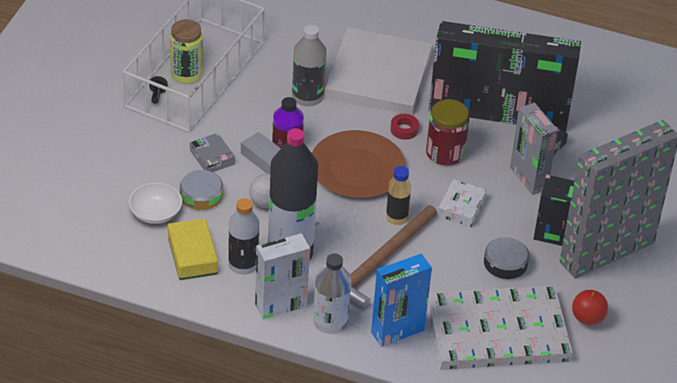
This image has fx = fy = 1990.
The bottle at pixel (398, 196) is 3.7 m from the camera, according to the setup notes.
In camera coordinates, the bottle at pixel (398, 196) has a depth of 3.7 m.
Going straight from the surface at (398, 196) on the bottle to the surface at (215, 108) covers 0.47 m.
